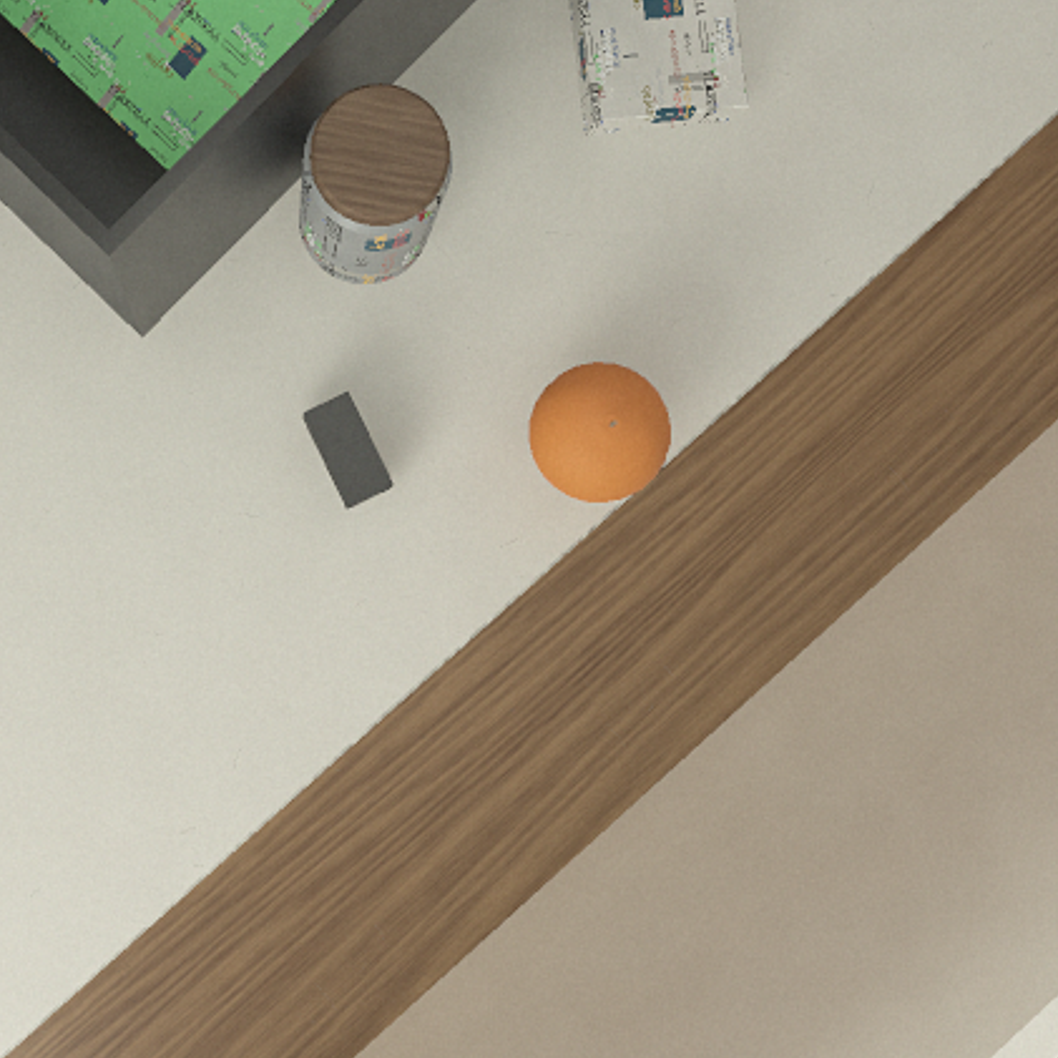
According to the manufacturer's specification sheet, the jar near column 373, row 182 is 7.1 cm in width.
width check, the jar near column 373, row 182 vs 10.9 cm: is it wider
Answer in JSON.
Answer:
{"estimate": false}
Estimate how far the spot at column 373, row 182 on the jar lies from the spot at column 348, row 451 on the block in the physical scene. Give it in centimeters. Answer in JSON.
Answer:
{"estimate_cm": 17.1}
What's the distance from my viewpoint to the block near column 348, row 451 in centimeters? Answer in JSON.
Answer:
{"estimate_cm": 101.6}
